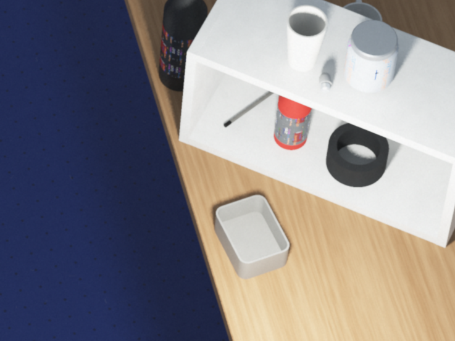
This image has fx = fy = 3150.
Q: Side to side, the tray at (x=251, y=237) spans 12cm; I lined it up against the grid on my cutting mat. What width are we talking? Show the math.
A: Physical span: about 12.0 cm (from the question)
No estimate is needed, so the answer is 12.0 cm.
